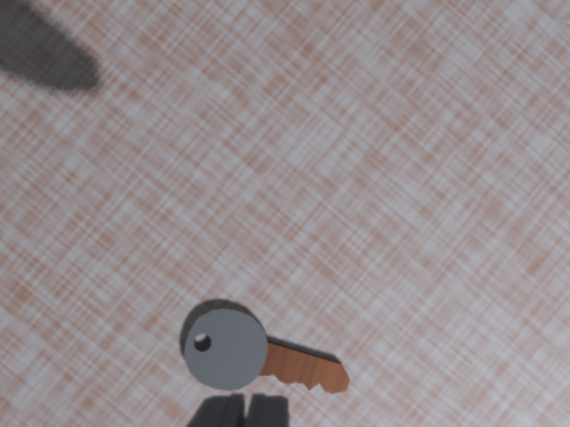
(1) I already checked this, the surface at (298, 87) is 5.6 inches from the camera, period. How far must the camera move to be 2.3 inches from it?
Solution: 3.3 inches.
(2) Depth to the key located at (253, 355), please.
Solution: 5.6 inches.
